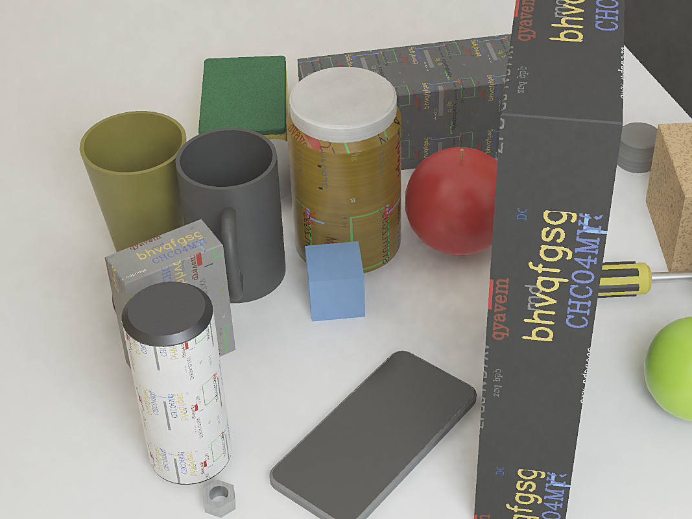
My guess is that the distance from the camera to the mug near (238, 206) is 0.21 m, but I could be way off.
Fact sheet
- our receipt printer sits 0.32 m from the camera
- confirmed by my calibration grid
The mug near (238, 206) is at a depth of 0.88 m.
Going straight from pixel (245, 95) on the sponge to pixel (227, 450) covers 0.363 m.
